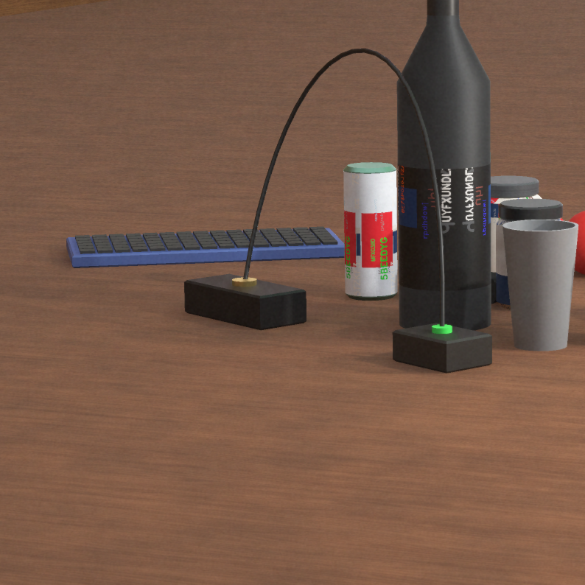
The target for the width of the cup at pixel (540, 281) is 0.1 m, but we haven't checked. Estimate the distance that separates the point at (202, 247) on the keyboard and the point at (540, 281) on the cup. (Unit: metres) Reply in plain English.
The 3D distance between the point at (202, 247) on the keyboard and the point at (540, 281) on the cup comes to 0.61 m.
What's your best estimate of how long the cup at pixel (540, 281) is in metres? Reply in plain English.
The true length of the cup at pixel (540, 281), not its pixel size, is 0.13 m.
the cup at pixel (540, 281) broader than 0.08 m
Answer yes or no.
no
